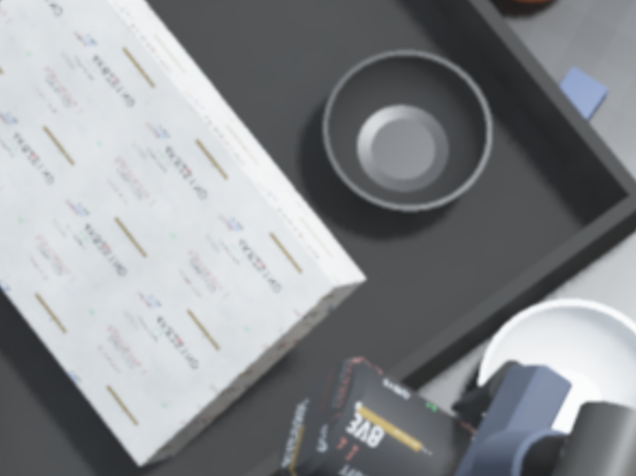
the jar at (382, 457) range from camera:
2.86 meters
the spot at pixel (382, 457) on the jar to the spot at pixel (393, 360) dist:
0.43 meters
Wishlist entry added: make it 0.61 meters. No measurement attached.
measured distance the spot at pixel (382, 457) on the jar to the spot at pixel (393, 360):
0.43 meters
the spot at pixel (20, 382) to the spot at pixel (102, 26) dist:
0.26 meters
